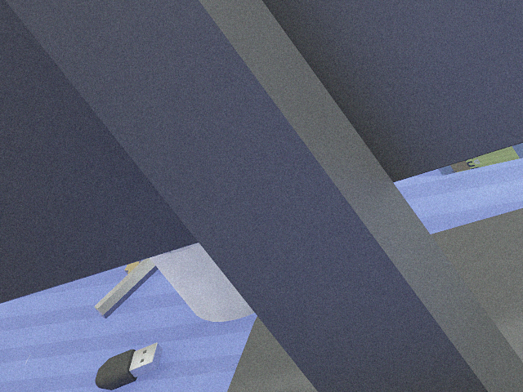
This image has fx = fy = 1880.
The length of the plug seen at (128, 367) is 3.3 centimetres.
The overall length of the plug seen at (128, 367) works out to 3.3 centimetres.
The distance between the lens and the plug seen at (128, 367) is 82.6 centimetres.
